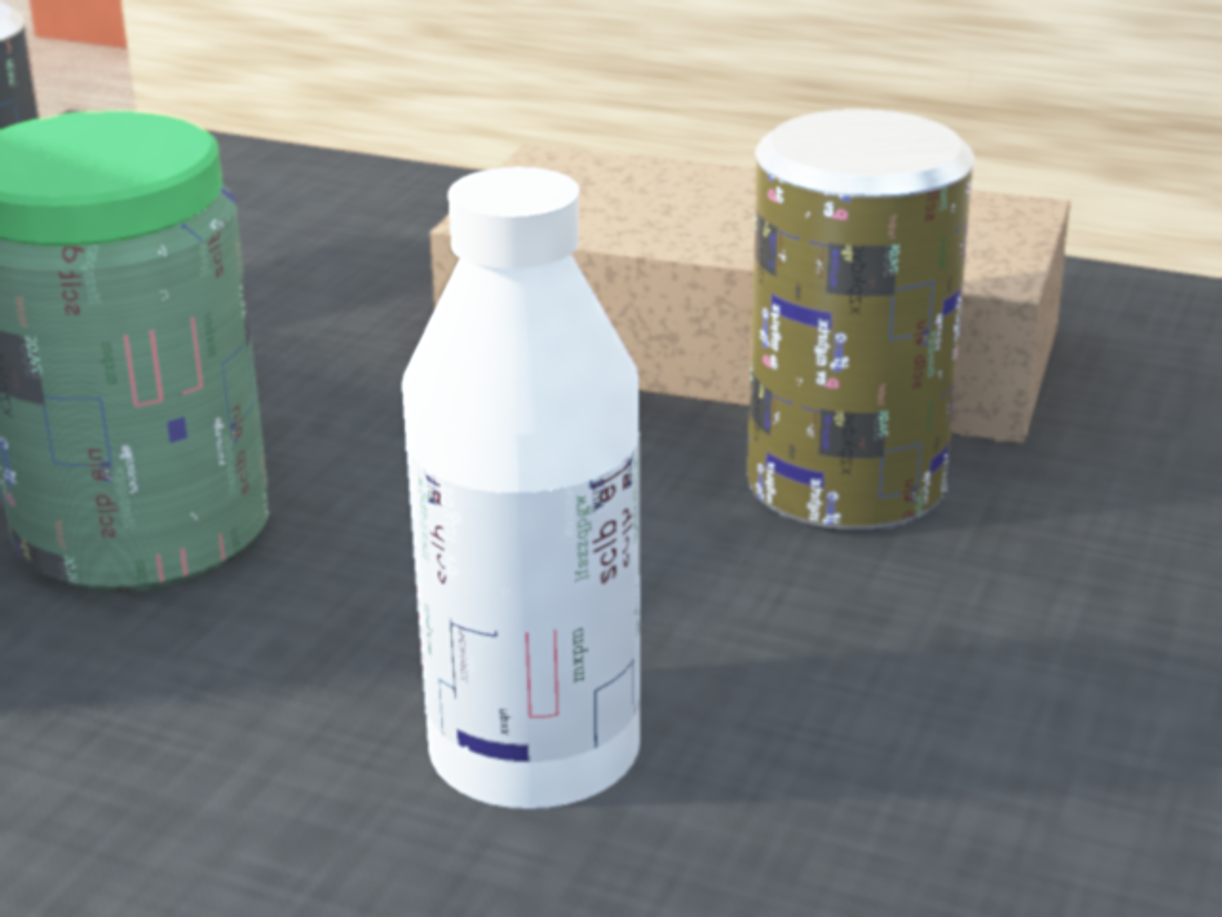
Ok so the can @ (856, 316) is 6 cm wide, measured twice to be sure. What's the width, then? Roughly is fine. 6 cm.
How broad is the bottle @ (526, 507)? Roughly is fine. ~5 cm.
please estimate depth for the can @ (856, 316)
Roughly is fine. ~55 cm.
